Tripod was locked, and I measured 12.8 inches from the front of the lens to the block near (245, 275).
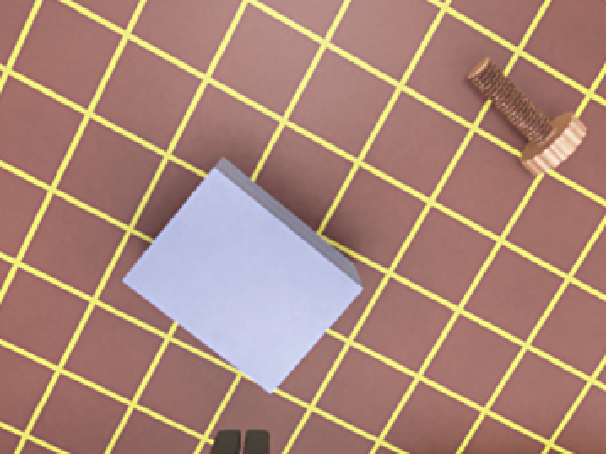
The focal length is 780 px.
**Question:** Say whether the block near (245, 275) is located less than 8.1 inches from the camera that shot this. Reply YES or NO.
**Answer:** NO

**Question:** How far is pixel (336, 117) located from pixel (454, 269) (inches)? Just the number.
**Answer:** 3.6

